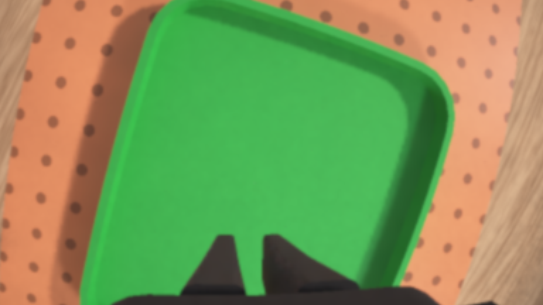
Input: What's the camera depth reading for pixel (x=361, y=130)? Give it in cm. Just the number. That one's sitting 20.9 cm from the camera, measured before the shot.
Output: 20.9
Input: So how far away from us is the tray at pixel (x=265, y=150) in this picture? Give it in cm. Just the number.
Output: 20.3
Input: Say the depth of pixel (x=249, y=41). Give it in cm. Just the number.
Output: 19.7
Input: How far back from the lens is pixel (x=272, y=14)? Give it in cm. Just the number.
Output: 18.4
